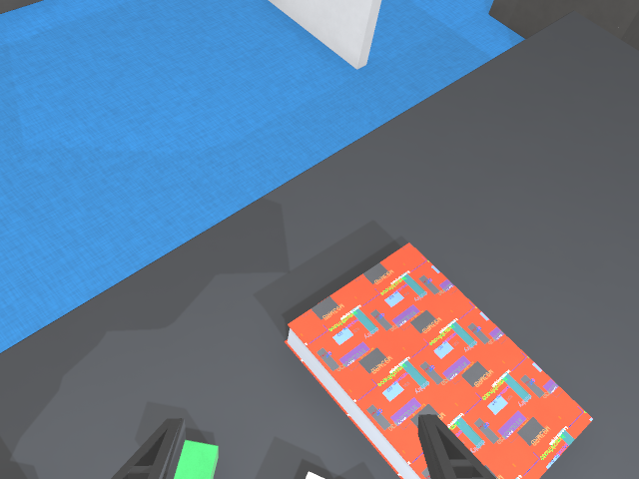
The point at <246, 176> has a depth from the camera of 162.7 cm.
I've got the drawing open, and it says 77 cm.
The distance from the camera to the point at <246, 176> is 77 cm.
